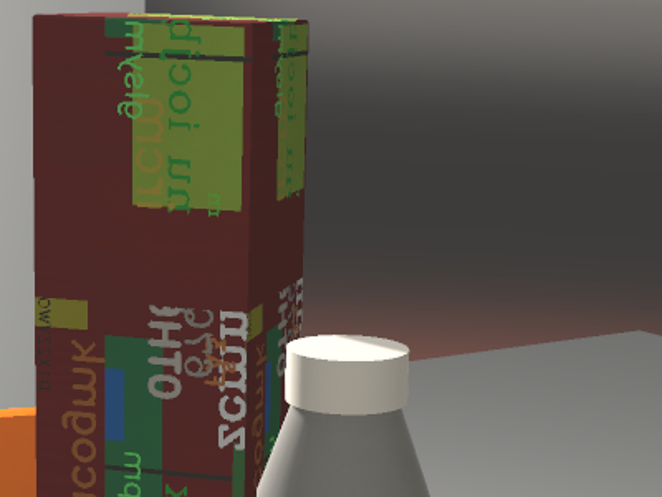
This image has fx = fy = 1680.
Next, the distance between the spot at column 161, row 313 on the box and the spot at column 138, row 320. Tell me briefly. Just about 8 millimetres.
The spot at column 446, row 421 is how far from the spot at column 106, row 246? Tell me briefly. About 4871 millimetres, straight-line.
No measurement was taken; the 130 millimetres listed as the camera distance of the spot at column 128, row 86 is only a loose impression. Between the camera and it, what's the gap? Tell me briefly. Close to 501 millimetres.
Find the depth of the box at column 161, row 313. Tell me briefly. Somewhere near 509 millimetres.
